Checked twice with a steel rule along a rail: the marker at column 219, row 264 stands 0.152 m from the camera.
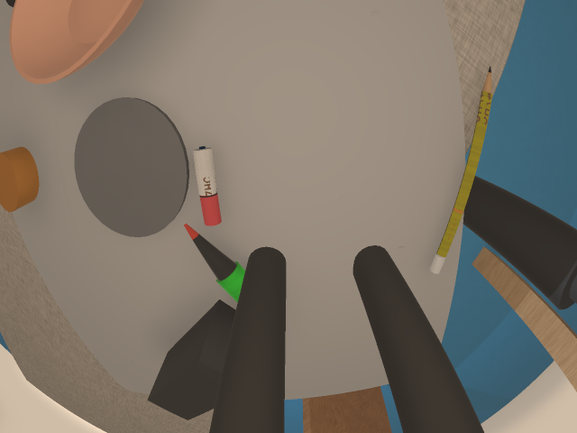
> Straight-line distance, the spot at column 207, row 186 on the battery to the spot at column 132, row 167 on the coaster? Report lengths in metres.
It comes to 0.054 m.
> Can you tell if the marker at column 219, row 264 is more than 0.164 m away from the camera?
No.
